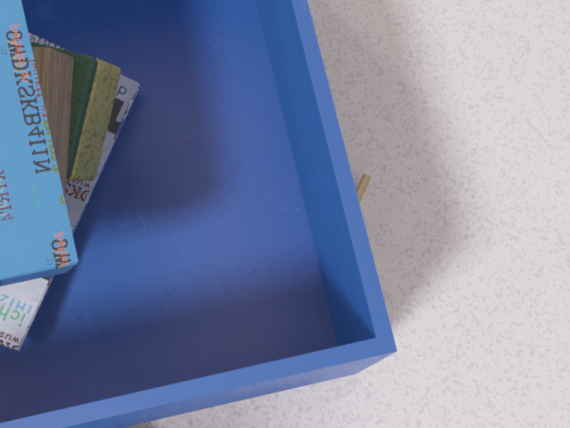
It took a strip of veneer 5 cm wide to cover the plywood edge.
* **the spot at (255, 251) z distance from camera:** 45 cm.
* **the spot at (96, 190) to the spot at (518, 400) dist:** 28 cm.
